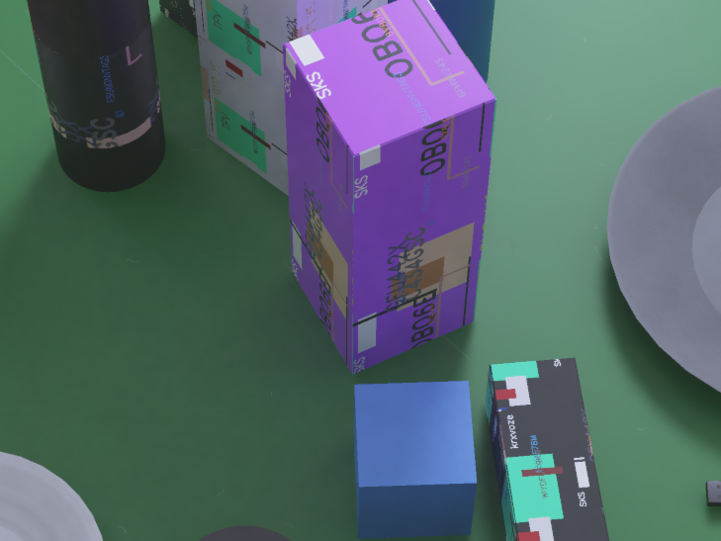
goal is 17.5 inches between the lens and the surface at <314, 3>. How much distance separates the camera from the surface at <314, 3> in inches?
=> Roughly 38.5 inches.
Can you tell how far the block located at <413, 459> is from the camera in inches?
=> The camera is 37.7 inches from the block located at <413, 459>.
